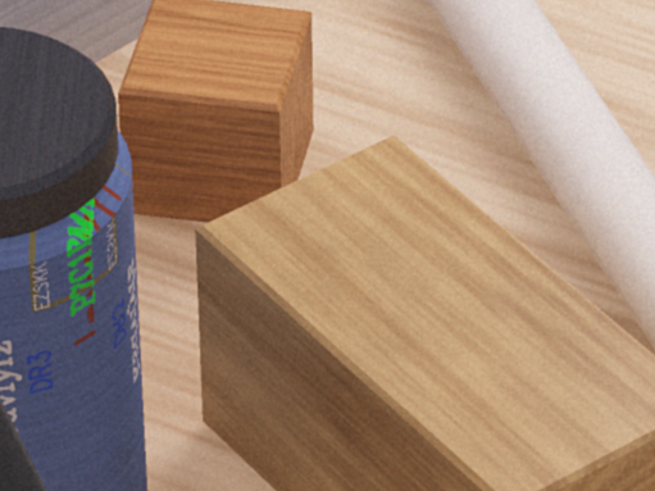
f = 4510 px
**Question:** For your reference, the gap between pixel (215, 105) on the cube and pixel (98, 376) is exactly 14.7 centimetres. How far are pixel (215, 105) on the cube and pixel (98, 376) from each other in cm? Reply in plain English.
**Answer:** The segment joining pixel (215, 105) on the cube and pixel (98, 376) has a length of 14.7 centimetres.

